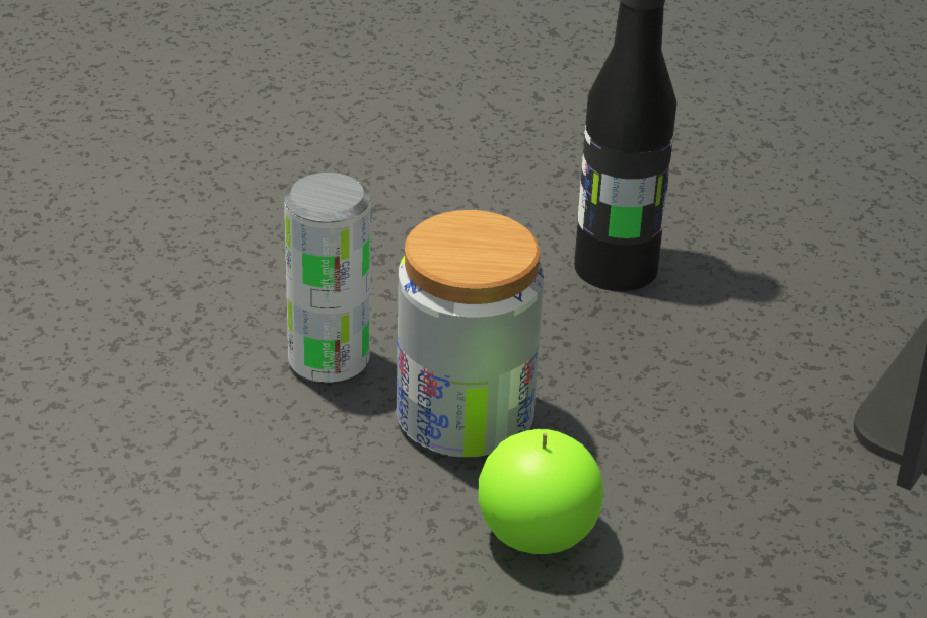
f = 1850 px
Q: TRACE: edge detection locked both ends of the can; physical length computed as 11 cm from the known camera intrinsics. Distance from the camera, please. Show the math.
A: True span ≈ 11.0 cm (as stated)
Endpoints: (327, 173), (327, 383)
Span in the image = 383 − 173 = 210 px
Distance = focal length × true span ÷ span in the image = 1850 × 11.0 ÷ 210 = 96.9 cm
